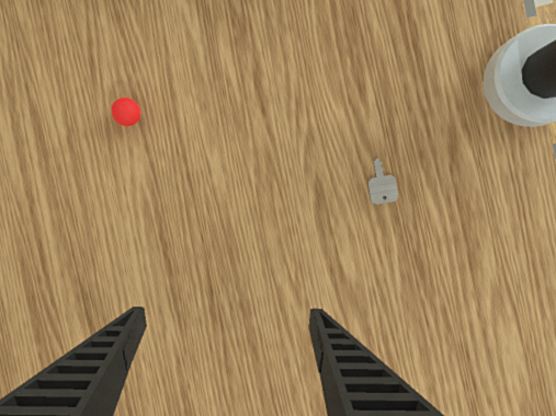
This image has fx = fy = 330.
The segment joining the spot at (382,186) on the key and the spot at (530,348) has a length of 216 mm.
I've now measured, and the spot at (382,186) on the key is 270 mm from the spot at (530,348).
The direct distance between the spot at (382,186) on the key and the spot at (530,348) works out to 270 mm.
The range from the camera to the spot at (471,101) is 427 mm.
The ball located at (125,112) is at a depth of 399 mm.
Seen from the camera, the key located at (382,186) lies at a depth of 428 mm.
